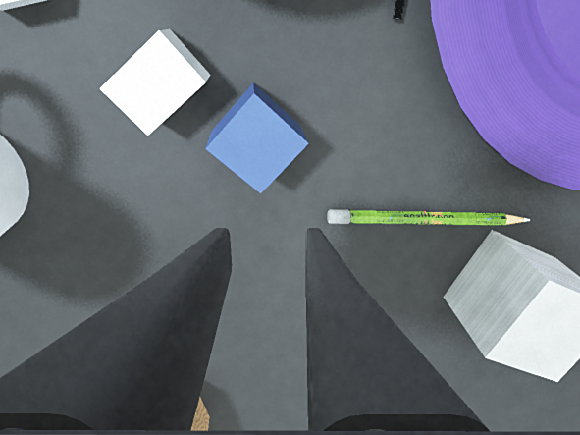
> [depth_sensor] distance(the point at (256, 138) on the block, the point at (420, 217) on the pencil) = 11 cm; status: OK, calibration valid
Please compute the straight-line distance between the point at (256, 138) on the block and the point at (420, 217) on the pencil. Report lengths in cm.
11 cm
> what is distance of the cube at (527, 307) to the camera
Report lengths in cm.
21 cm
